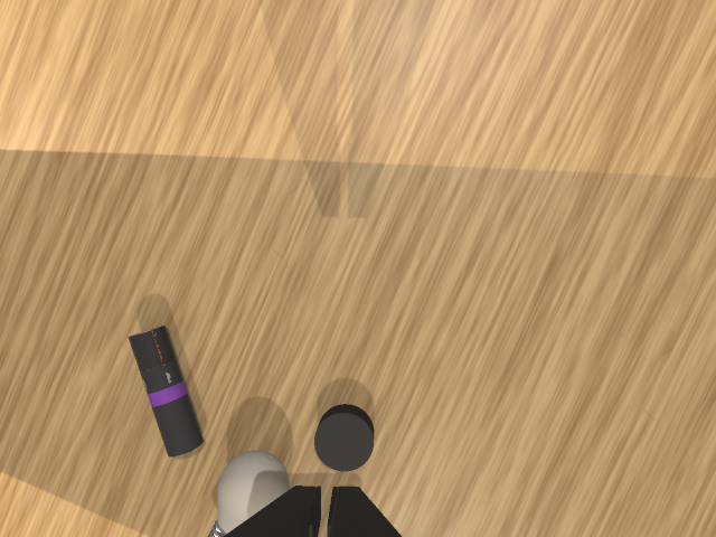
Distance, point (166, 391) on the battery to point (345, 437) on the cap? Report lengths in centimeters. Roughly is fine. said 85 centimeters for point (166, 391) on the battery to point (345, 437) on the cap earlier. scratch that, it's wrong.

7

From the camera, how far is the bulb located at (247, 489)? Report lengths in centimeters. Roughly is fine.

18

